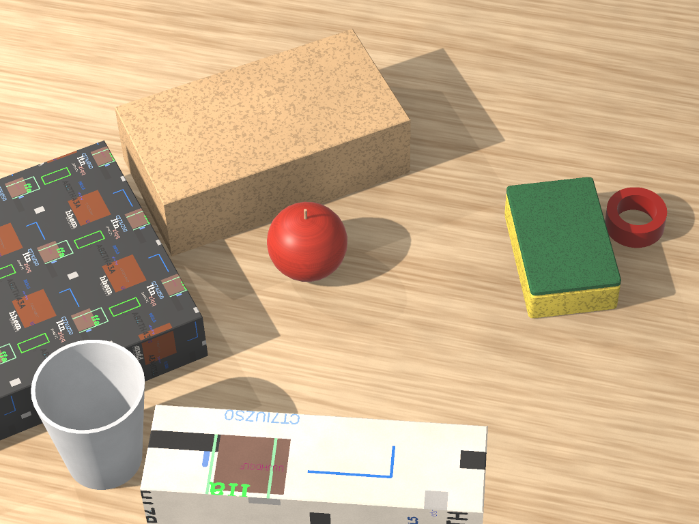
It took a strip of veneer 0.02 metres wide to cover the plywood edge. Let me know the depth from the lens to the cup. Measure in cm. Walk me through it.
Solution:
Real size ≈ 11.4 cm
Opposite edges: (87, 340), (87, 487)
Size in the image = 487 - 340 = 147 px
Focal length ≈ 1840 px
Distance from the camera = focal length * real size / size in the image = 1840 * 11.4 / 147 = 142.7 cm
